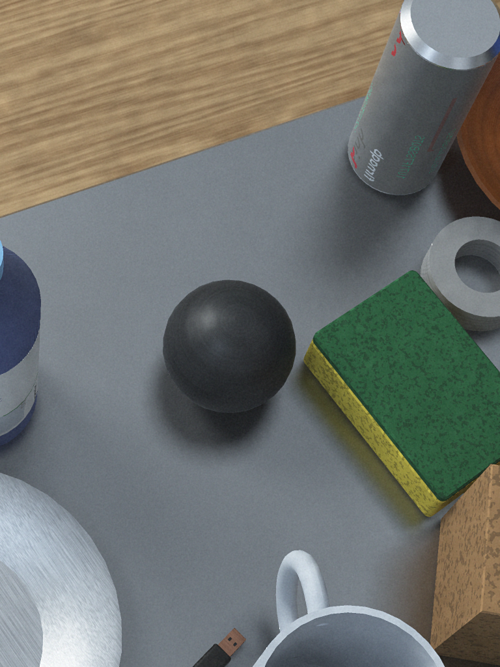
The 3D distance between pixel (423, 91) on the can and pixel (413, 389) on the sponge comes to 5.9 inches.
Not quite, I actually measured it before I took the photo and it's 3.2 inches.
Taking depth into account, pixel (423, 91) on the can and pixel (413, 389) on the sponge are 3.2 inches apart.
